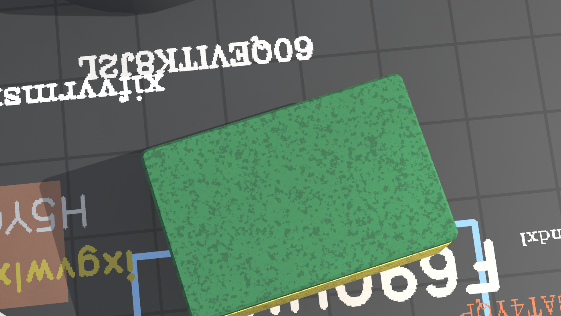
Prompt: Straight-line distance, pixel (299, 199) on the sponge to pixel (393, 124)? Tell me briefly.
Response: ~4.4cm

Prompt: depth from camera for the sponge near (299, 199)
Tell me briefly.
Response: 41.5cm, roughly.

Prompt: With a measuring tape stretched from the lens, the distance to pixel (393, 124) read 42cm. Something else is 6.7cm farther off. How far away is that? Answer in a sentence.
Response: Going by the figure you gave, it's 48.7cm.

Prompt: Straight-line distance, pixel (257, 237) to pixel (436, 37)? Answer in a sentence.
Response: I get 11.6cm.

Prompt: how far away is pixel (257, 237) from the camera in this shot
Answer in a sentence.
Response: It's 40.9cm away.

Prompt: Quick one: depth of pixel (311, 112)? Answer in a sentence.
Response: The depth is 42cm.

